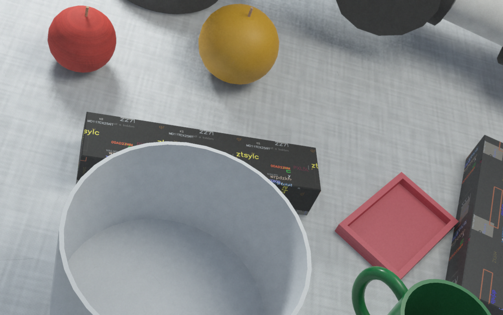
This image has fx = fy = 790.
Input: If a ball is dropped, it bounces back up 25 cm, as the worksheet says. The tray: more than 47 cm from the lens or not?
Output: yes
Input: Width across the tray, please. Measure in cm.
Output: 6.9 cm
